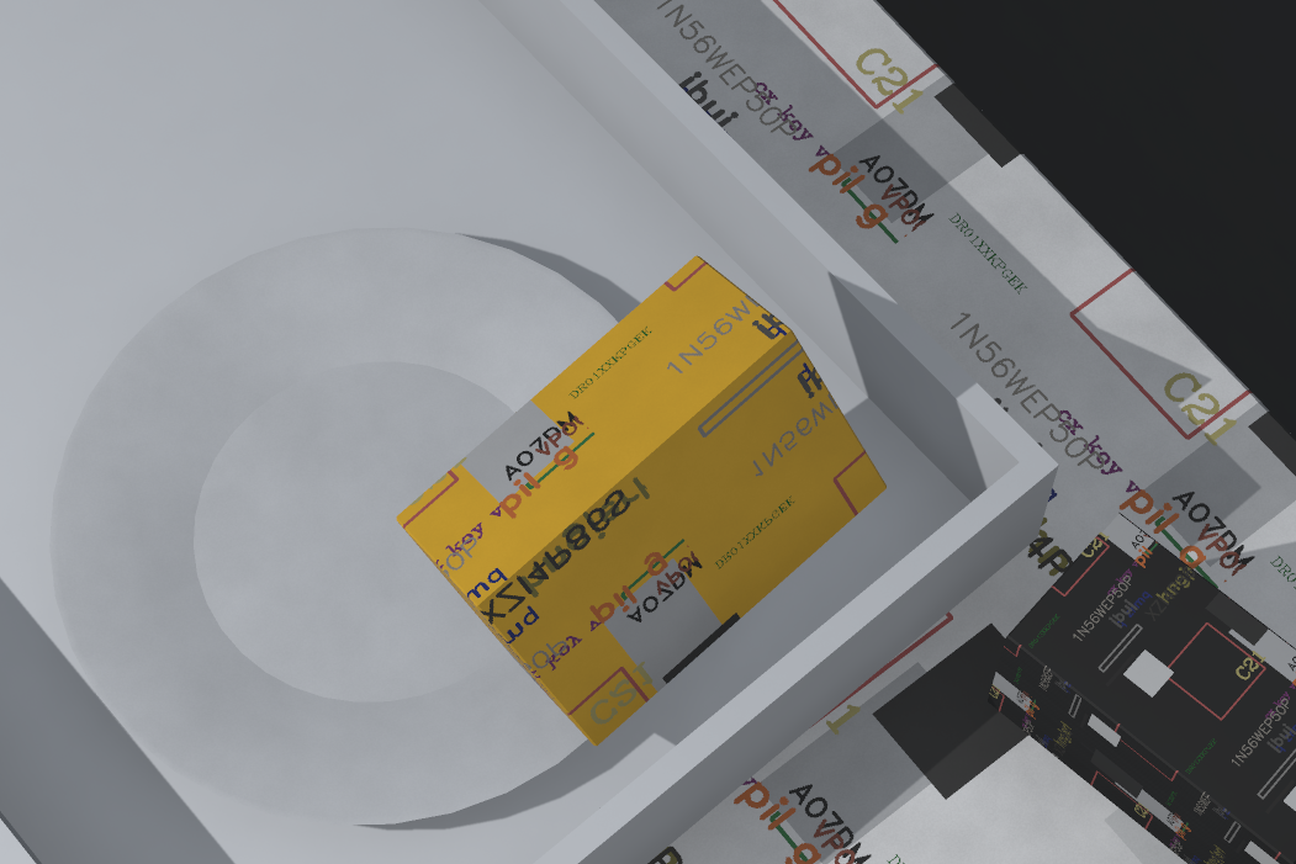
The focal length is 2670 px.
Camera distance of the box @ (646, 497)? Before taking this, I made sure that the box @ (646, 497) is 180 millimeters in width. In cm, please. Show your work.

Real size = 18.0 cm (your figure)
Edges: (493, 633), (809, 359)
Size in the image = sqrt((809 - 493)^2 + (633 - 359)^2) = 418 px
Depth = focal length * real size / size in the image = 2670 * 18.0 / 418 = 115.0 cm
